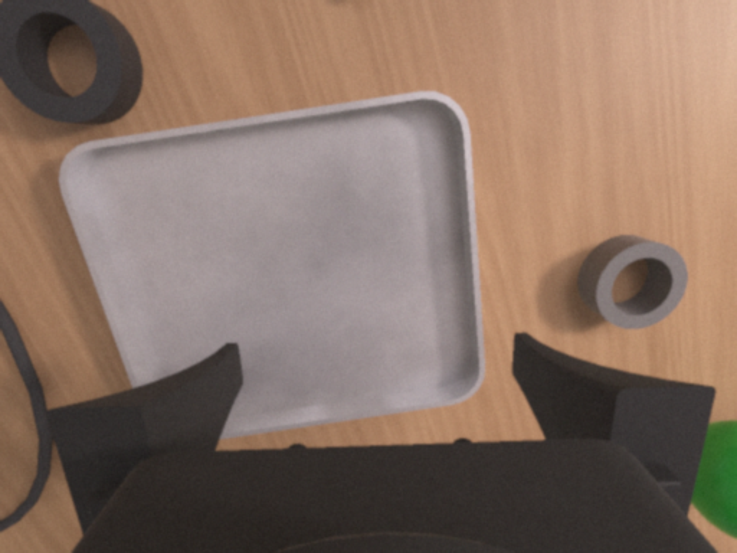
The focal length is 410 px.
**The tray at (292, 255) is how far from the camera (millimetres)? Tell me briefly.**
I'd estimate 219 mm.

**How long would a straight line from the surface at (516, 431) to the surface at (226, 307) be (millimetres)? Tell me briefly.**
I'd say 193 mm.

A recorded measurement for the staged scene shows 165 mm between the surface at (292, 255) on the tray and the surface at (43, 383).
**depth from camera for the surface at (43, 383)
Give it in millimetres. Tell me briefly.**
The camera is 238 mm from the surface at (43, 383).

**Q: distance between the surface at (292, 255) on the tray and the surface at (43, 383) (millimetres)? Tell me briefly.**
I'll go with the given 165 mm.

